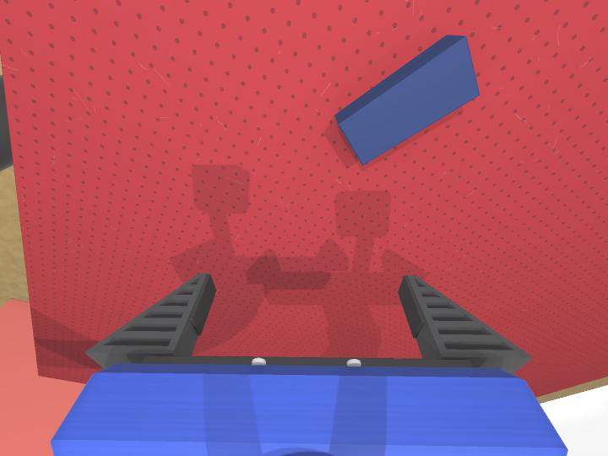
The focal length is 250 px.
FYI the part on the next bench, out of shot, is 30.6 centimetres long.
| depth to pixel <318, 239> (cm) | 24.9 |
